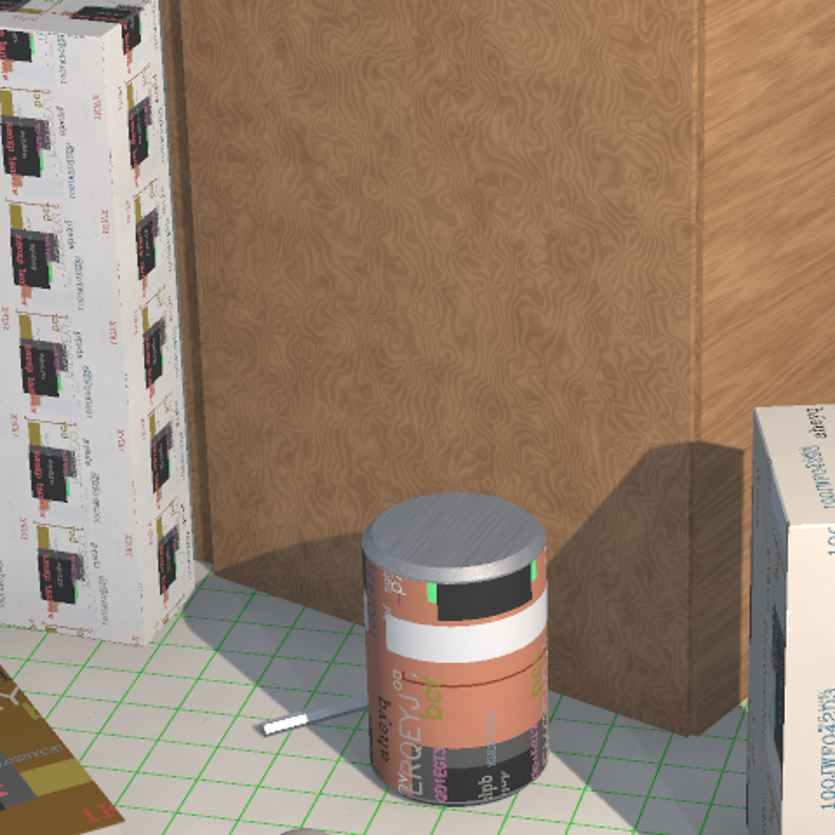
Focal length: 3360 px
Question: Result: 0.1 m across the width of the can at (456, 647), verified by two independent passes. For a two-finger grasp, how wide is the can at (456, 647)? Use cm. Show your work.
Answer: Physical size ≈ 10.0 cm (from the question)
No estimate is needed, so the answer is 10.0 cm.
